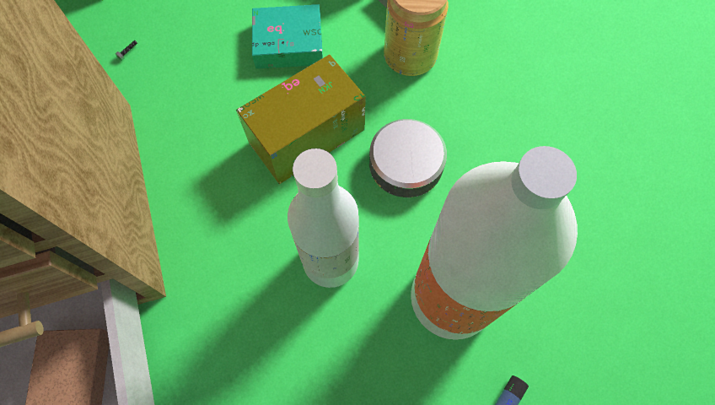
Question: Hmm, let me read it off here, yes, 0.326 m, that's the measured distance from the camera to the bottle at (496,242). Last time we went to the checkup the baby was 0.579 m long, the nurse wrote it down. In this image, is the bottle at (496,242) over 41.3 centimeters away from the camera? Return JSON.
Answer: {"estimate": false}

